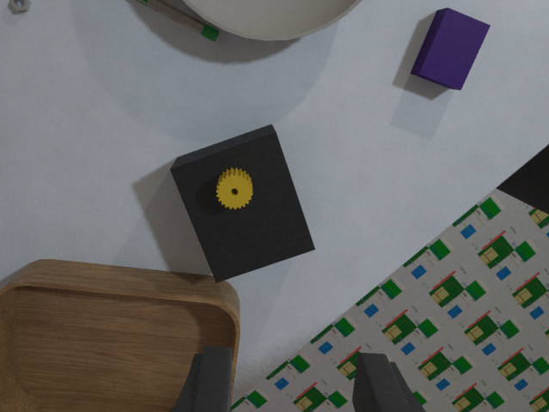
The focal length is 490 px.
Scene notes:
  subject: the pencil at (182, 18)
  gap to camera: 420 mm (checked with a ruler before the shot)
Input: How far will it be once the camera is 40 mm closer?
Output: 380 mm
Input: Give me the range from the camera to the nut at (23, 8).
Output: 411 mm
